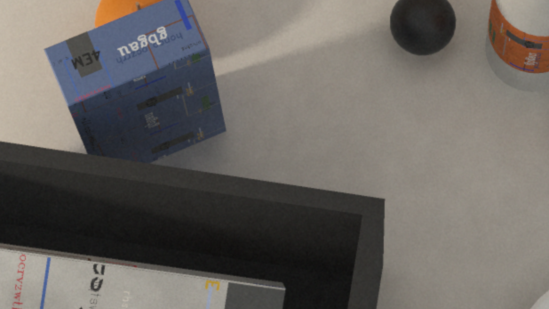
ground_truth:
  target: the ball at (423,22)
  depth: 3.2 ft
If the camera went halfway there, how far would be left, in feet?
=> 1.6 ft
